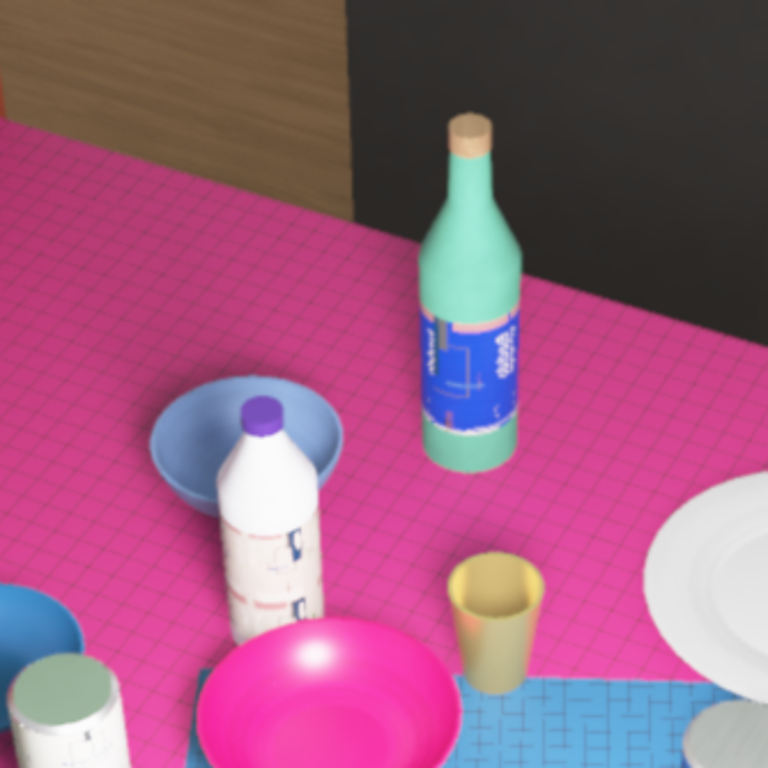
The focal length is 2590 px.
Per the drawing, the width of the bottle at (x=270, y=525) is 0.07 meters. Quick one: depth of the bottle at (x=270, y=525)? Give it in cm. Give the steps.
True size: about 7.0 cm (from the question)
Edge pixels: (222, 522), (316, 517)
Apparent size = sqrt((316 - 222)^2 + (522 - 517)^2) = 94 px
Distance from the camera = focal length * true size / apparent size = 2590 * 7.0 / 94 = 192.9 cm
